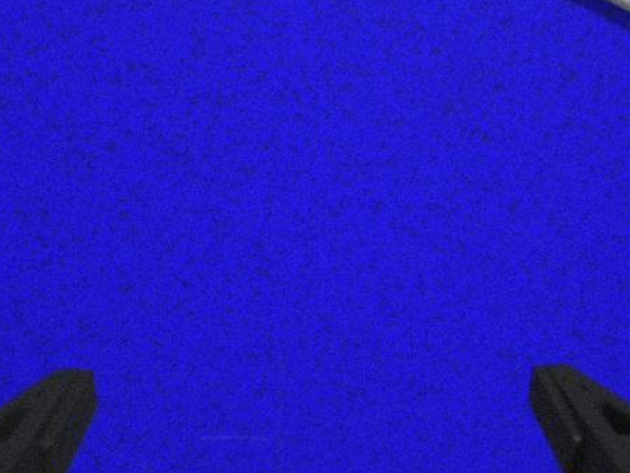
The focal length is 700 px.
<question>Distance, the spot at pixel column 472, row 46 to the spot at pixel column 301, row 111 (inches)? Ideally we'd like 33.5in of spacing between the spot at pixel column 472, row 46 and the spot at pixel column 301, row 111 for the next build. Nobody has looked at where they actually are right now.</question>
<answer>2.3</answer>
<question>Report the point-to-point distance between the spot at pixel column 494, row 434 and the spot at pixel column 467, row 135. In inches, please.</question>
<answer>4.8</answer>
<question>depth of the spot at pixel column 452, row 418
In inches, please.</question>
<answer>10.8</answer>
